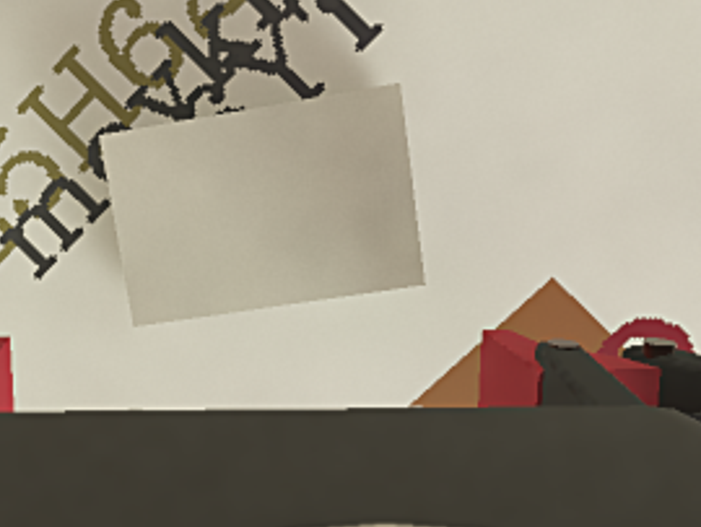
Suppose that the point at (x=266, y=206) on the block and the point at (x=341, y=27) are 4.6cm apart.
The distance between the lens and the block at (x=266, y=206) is 15.8cm.
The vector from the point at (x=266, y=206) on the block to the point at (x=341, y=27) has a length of 4.6cm.
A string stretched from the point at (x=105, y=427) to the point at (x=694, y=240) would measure 15.1cm.
